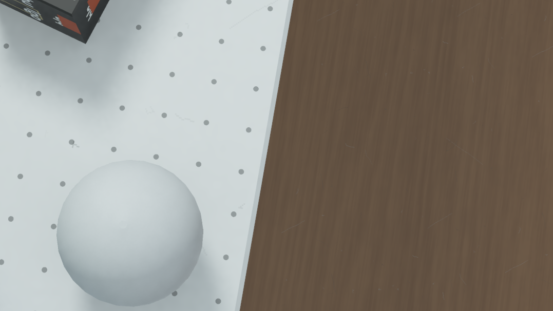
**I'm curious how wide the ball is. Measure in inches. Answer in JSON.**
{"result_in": 2.1}

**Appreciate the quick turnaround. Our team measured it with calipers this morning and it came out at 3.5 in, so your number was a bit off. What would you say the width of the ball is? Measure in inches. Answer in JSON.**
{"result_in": 3.5}

